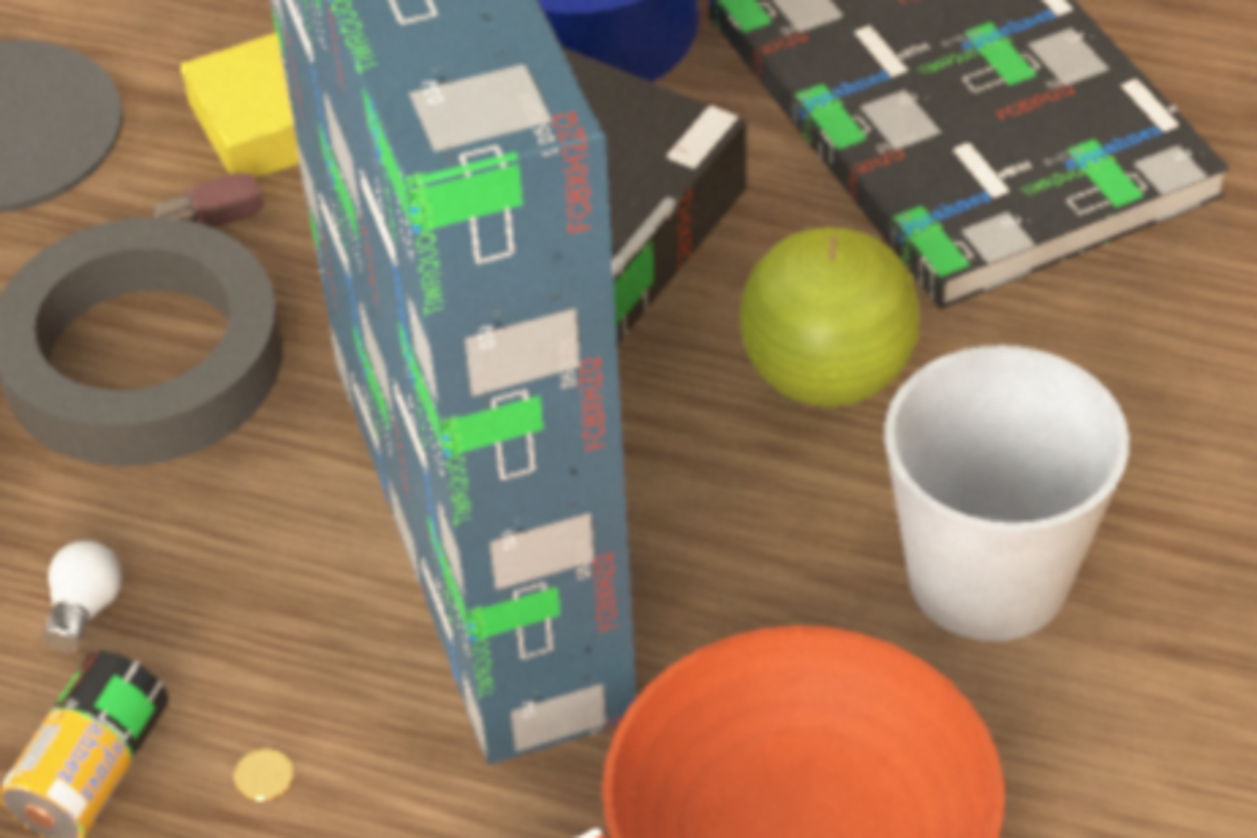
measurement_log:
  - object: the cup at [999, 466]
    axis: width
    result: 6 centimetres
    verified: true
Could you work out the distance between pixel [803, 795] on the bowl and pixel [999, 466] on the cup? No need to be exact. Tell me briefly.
Straight line: 12 centimetres.

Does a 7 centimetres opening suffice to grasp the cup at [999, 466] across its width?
Yes.

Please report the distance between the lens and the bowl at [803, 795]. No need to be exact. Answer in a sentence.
The depth is 70 centimetres.

